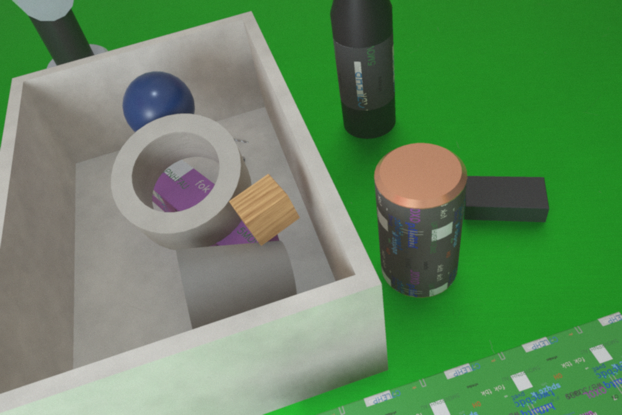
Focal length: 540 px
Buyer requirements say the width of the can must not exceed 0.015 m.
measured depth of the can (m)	0.376
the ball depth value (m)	0.483
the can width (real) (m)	0.063
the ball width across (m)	0.062
